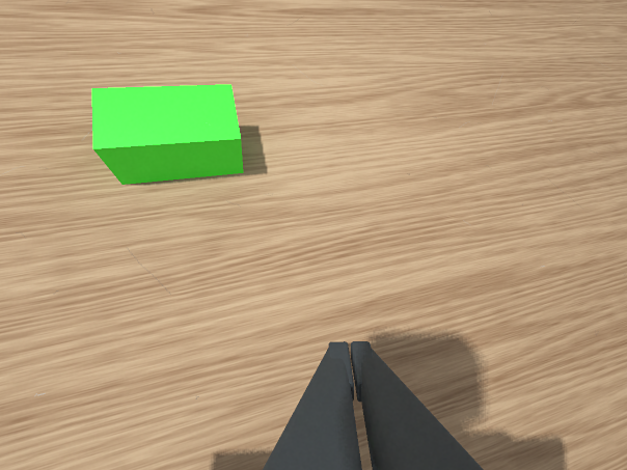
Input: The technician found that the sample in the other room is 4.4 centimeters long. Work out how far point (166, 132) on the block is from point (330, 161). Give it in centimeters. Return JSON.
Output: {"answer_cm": 8.1}
